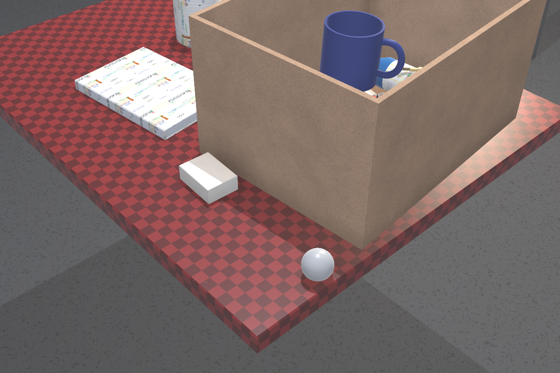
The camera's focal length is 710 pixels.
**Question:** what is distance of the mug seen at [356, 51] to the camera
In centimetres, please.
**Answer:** Close to 96.6 cm.

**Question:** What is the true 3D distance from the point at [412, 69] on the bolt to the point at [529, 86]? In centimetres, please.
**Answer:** approx 158.9 cm

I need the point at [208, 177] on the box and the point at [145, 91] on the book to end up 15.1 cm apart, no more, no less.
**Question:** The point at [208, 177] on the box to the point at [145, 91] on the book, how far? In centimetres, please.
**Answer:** The distance is about 25.9 cm.

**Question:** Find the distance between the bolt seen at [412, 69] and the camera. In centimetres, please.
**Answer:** It's 112.3 cm away.

